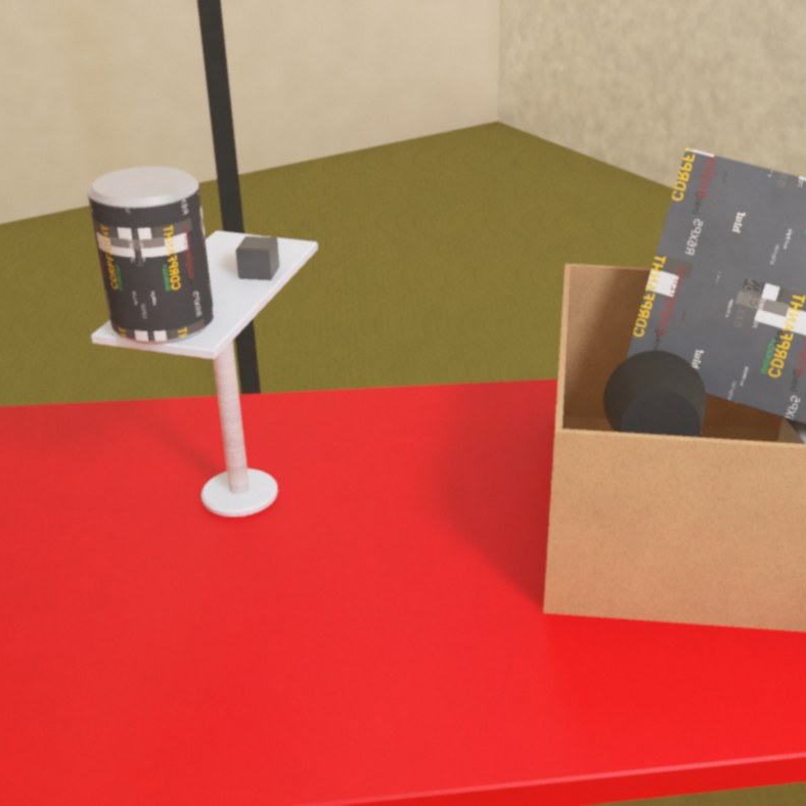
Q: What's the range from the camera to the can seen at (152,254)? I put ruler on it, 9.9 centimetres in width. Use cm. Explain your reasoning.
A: Physical span = 9.9 cm, as given
Opposite edges: (100, 263), (206, 246)
Span in pixels = sqrt((206 - 100)**2 + (263 - 246)**2) = 107 px
Focal length ~ 1070 px
Distance from the camera = focal length * physical span / span in pixels = 1070 * 9.9 / 107 = 99.0 cm
